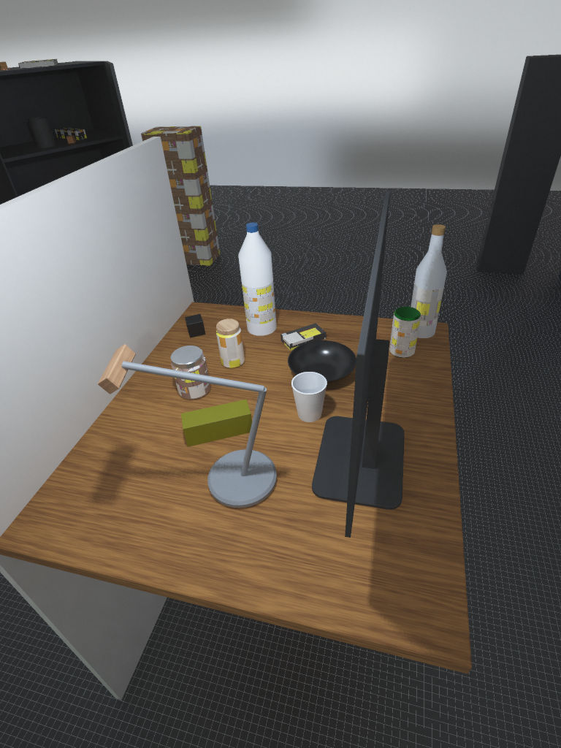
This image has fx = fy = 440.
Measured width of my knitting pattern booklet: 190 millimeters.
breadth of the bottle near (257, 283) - 83 millimeters.
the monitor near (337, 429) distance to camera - 951 millimeters.
